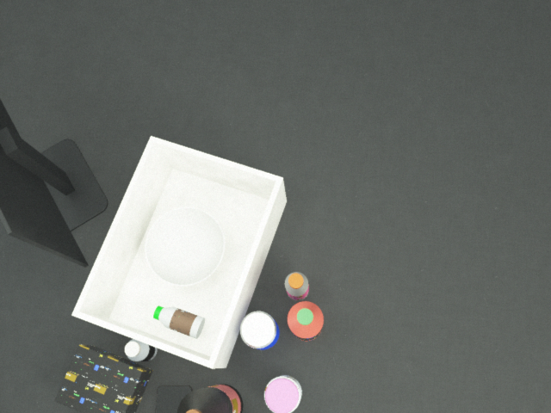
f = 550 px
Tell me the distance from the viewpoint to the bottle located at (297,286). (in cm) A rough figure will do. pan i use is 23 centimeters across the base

110

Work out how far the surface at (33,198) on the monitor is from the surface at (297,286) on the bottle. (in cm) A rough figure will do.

54

